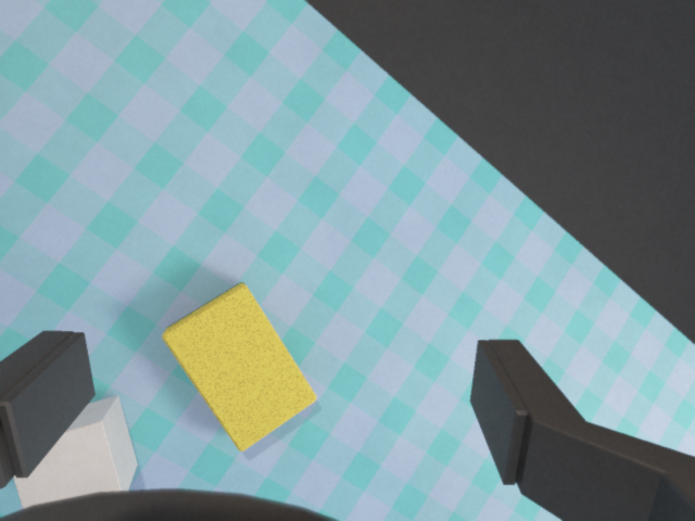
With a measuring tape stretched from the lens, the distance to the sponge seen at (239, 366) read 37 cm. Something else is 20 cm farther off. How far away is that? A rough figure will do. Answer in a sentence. That would be 57 cm.
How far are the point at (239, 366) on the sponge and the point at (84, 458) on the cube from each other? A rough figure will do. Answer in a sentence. It comes to 12 cm.
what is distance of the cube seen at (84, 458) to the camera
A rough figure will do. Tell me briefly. 32 cm.
